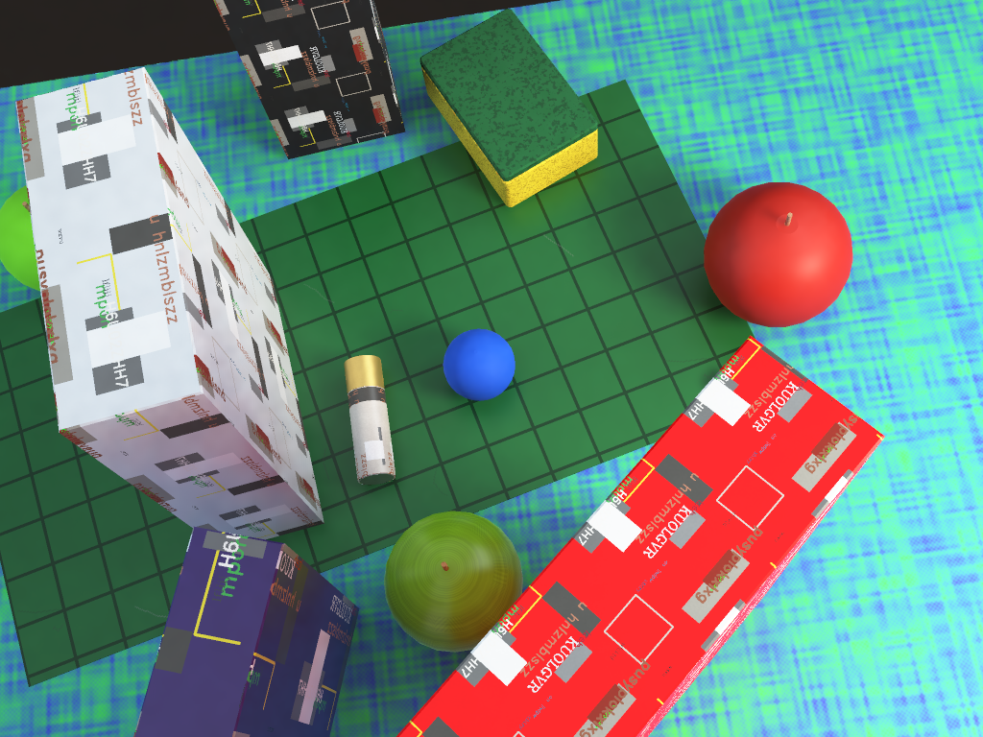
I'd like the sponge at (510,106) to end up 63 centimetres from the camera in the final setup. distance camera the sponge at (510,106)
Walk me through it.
True span ≈ 10.5 cm
Endpoints: (460, 34), (561, 176)
Span in pixels = √((561 - 460)² + (176 - 34)²) = 174 px
Focal length ≈ 1200 px
Distance = focal length · true span / span in pixels = 1200 · 10.5 / 174 = 72.4 cm
